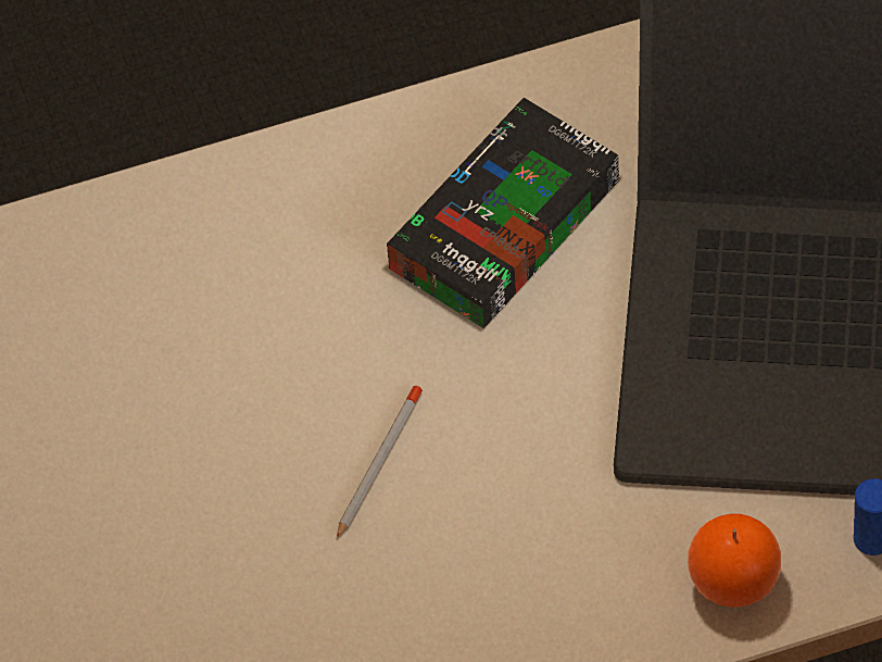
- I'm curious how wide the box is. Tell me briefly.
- Close to 0.3 feet.
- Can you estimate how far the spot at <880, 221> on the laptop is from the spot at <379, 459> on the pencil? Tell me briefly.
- About 1.3 feet.
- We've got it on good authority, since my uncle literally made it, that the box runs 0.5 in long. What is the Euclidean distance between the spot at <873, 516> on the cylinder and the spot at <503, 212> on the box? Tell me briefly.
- Close to 1.2 feet.
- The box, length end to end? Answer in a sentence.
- About 0.5 feet, going by the photo. Is 0.5 in a typo?
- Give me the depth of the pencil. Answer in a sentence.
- The camera is 12.2 feet from the pencil.
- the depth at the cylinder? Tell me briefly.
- 12 feet or so.
